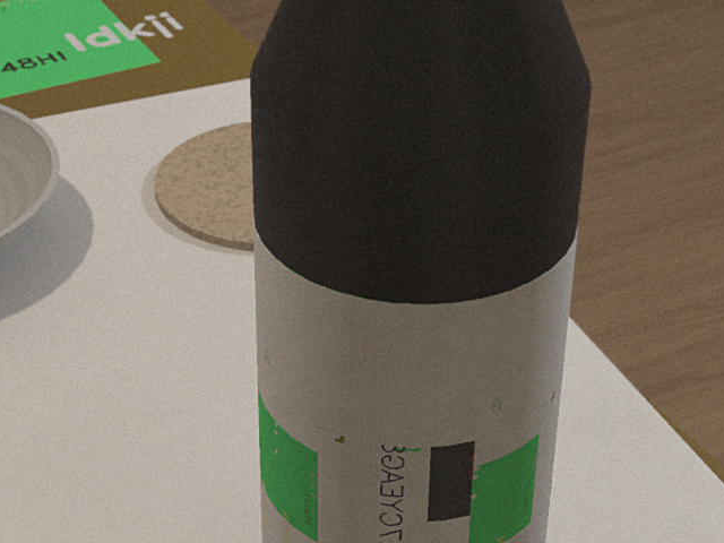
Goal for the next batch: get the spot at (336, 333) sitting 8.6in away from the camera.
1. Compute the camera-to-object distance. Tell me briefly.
14.5in.
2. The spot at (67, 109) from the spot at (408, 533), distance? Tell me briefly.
Somewhere around 15.8in.
